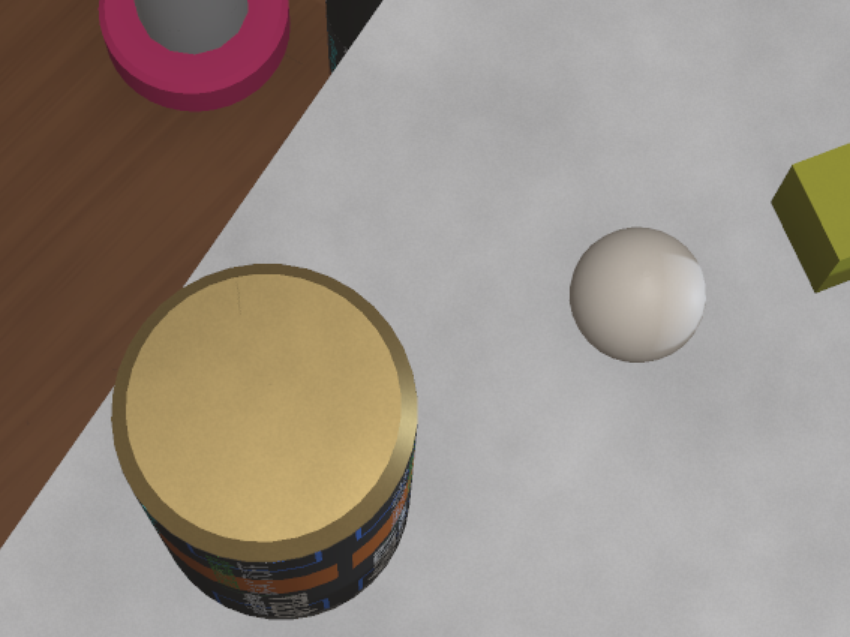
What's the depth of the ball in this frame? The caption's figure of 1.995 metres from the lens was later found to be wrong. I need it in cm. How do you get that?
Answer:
Physical size ≈ 3.9 cm
Endpoints: (570, 294), (705, 294)
Size in pixels = 705 - 570 = 135 px
Focal length ≈ 1890 px
Distance from the camera = focal length × physical size / size in pixels = 1890 × 3.9 / 135 = 54.6 cm
